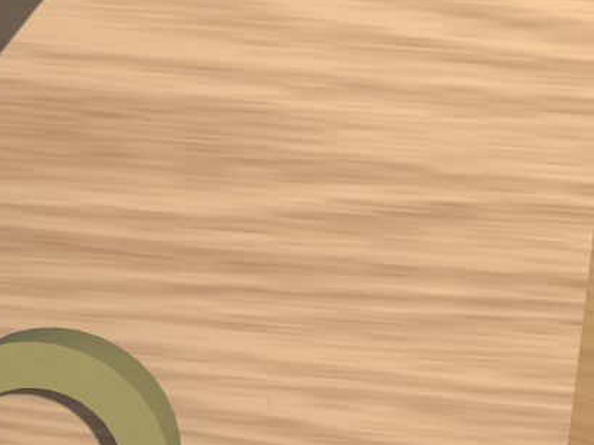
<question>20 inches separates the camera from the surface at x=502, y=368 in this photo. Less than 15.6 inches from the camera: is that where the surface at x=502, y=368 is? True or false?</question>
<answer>false</answer>
